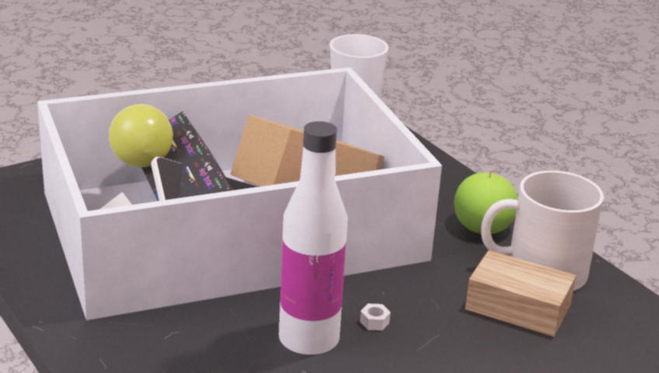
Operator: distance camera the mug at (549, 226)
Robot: around 1202 millimetres
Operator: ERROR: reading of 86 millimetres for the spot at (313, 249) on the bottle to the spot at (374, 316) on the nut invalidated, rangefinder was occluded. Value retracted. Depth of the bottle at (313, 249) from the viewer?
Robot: around 1066 millimetres
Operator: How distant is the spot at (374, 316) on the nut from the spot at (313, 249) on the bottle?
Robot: around 135 millimetres
